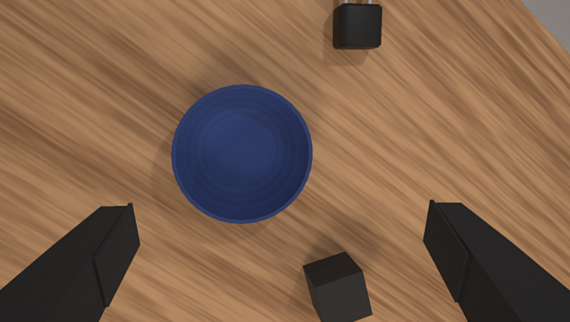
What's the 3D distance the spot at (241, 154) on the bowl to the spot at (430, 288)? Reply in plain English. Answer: Going straight from the spot at (241, 154) on the bowl to the spot at (430, 288) covers 8.7 in.
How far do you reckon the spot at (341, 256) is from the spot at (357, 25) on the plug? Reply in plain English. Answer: The distance from the spot at (357, 25) on the plug to the spot at (341, 256) is 7.4 in.
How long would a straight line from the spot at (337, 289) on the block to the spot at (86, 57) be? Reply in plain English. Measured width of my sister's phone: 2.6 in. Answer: The straight-line distance between the spot at (337, 289) on the block and the spot at (86, 57) is 10 in.
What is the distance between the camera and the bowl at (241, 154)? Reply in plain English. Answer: The bowl at (241, 154) sits 12.5 in from the camera.
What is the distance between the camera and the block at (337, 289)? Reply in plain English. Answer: The depth at the block at (337, 289) is 12.4 in.
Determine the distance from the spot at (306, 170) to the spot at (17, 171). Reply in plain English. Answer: Measured point to point, the spot at (306, 170) and the spot at (17, 171) are 8.3 in apart.
